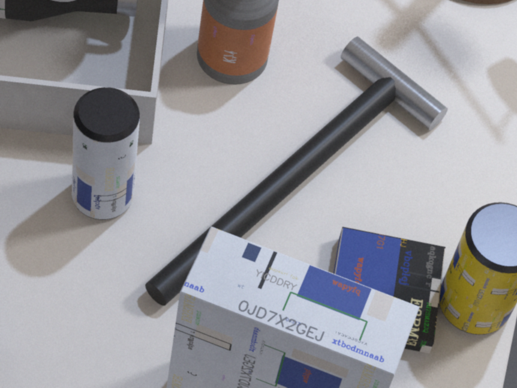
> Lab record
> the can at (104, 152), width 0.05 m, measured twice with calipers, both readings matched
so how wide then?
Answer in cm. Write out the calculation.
Actual span = 5.0 cm (given)
There's nothing to calculate: the width is 5.0 cm.
